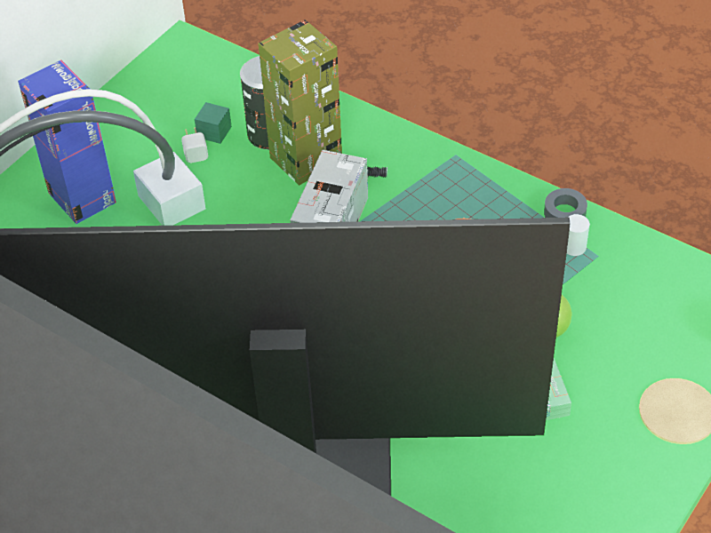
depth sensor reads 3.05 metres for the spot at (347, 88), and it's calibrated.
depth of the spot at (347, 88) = 3.05 metres
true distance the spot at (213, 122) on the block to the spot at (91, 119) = 0.29 metres
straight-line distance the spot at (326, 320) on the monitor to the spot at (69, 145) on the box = 0.49 metres
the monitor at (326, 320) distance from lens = 1.26 metres
